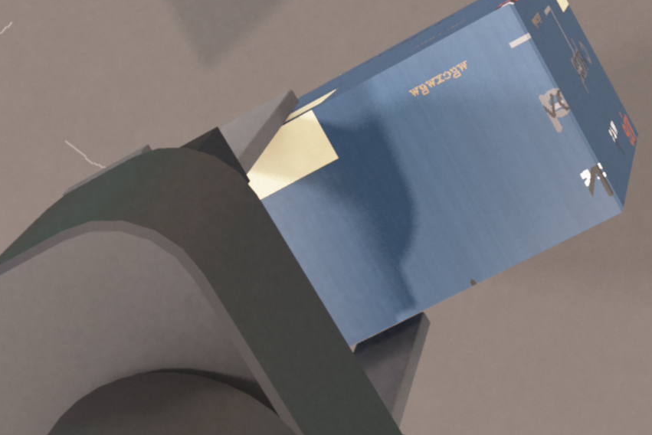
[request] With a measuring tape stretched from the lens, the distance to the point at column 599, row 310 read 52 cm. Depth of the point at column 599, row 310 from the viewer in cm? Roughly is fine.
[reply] Depth: 52 cm.
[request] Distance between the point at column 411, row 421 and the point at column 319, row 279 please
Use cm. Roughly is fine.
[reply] 18 cm
